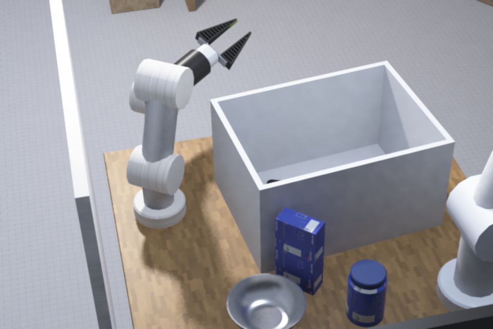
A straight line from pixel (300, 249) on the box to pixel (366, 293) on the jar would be 15 cm long.
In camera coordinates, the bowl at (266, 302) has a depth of 180 cm.
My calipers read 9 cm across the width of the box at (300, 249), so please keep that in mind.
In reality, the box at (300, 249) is 9 cm wide.
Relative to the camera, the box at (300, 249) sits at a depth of 171 cm.
